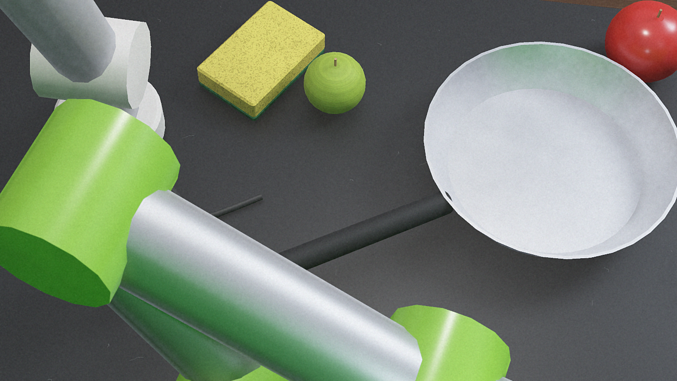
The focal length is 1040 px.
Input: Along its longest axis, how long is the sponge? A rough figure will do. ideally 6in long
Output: 5in
